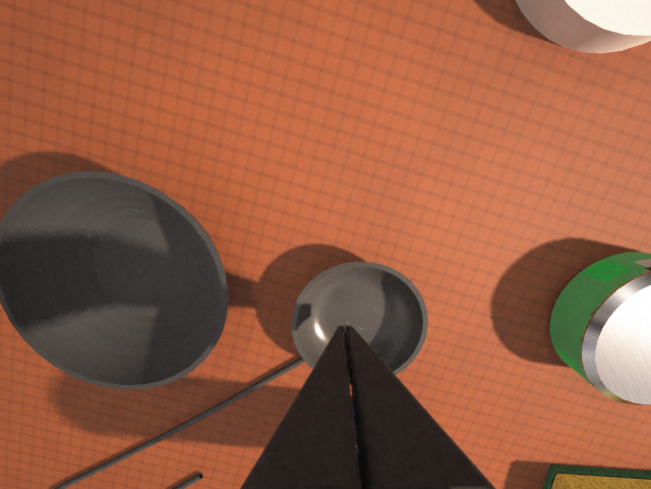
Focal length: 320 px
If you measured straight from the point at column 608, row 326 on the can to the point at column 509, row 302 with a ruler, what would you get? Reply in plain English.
About 4.8 centimeters.
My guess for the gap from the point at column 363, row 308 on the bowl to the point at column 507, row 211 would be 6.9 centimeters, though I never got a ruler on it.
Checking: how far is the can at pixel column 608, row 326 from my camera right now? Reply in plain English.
16.6 centimeters, roughly.
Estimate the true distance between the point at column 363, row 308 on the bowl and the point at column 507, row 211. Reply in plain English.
They're about 10.3 centimeters apart.
